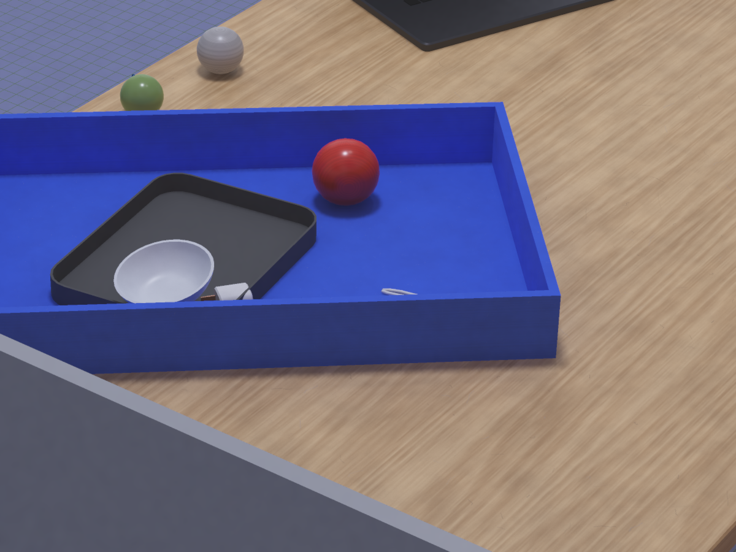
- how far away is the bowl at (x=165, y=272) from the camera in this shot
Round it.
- 2.5 m
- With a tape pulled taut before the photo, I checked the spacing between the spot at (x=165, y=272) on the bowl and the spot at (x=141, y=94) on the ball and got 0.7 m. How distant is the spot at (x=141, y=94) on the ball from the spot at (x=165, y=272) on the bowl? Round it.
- 0.7 m
